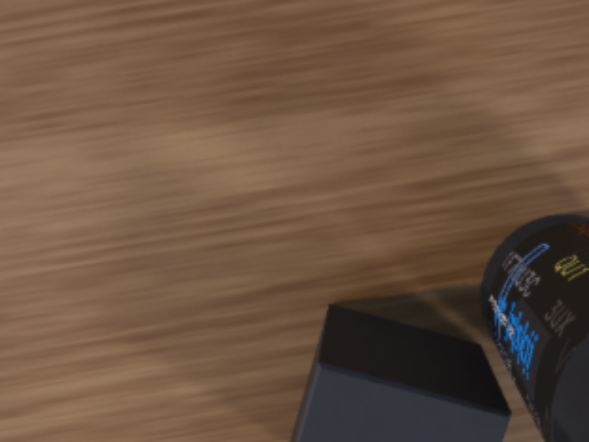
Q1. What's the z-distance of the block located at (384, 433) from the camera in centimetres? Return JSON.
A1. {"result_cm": 19}

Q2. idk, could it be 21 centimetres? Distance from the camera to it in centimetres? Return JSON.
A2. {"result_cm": 19}

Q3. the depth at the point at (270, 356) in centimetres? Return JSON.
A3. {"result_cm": 24}

